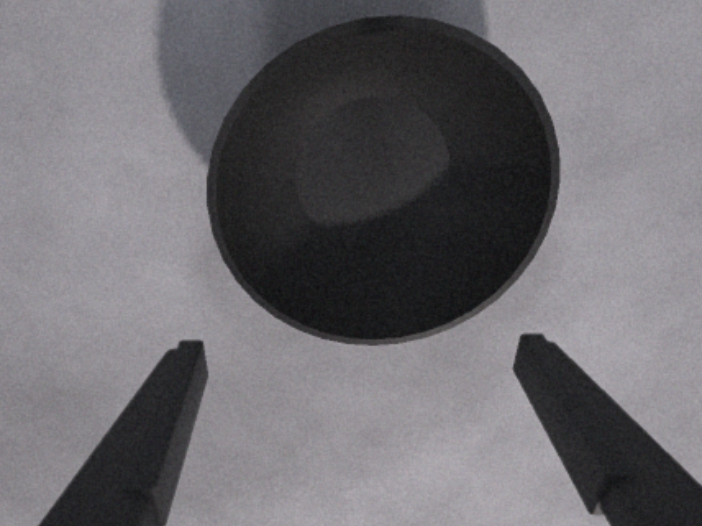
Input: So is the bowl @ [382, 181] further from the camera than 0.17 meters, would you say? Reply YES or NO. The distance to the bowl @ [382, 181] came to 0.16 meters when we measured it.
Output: NO
